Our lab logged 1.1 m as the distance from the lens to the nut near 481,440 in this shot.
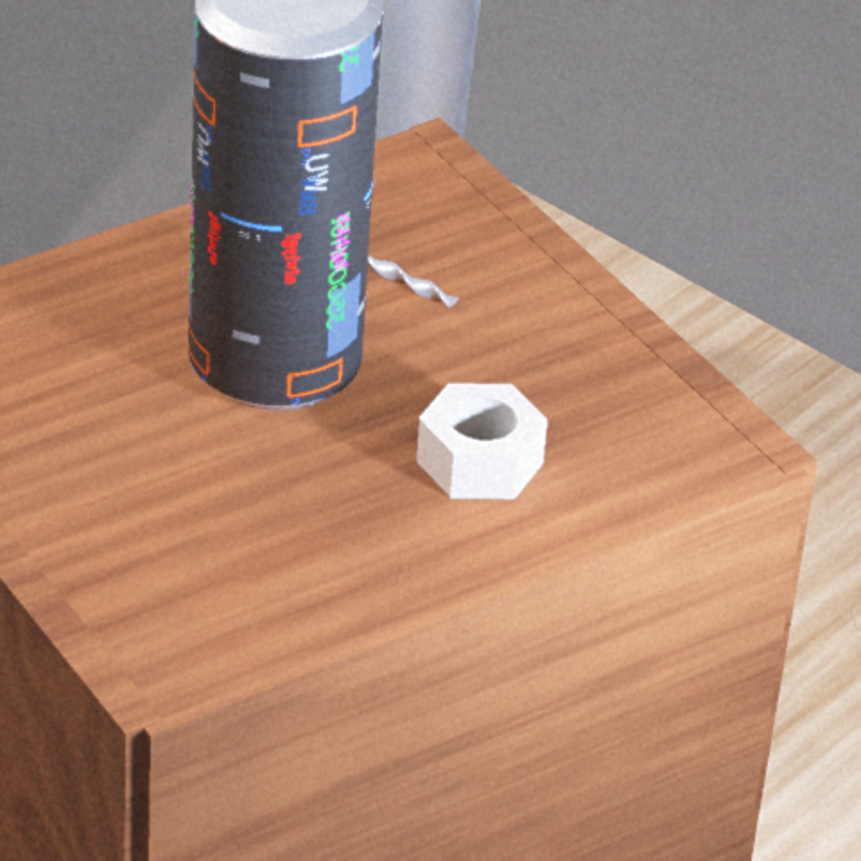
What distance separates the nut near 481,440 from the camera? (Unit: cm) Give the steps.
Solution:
Distance = 110.0 cm (your figure)
No estimate is needed, so the answer is 110.0 cm.
